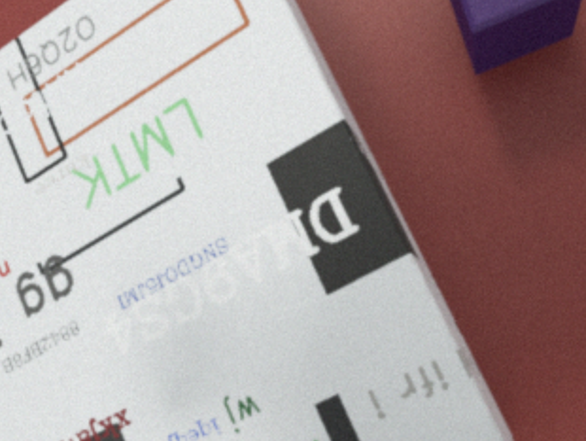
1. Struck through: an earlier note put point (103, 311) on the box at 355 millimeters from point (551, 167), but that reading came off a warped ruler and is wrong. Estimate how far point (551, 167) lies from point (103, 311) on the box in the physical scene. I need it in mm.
Around 143 millimeters.
